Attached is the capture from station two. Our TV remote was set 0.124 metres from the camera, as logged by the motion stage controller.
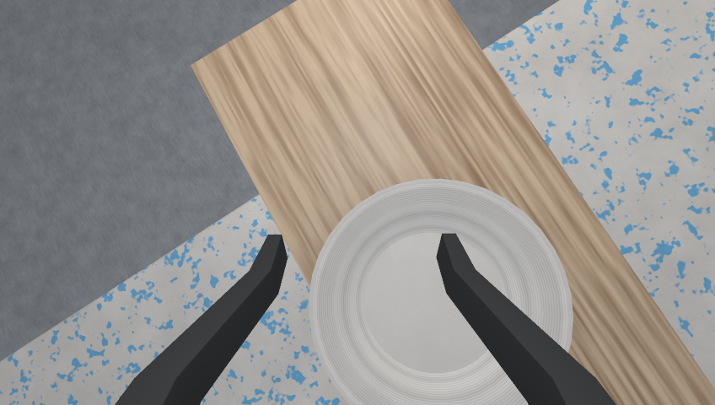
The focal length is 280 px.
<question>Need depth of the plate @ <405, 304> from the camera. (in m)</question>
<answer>Somewhere near 0.221 metres.</answer>
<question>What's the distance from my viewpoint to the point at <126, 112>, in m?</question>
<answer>1.052 metres, roughly.</answer>
